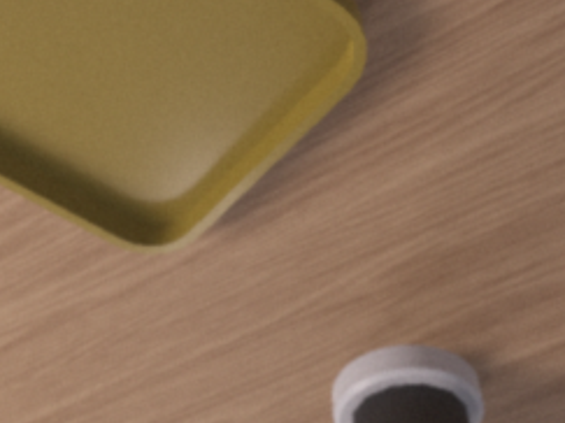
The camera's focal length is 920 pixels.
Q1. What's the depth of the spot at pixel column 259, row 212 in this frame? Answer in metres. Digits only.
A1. 0.481

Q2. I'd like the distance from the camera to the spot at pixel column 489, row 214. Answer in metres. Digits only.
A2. 0.484

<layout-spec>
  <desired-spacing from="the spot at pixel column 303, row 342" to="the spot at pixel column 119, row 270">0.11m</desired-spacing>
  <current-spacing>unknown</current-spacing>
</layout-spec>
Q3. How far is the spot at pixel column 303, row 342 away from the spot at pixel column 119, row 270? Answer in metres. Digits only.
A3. 0.119

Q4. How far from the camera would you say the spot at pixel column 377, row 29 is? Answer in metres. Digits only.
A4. 0.407

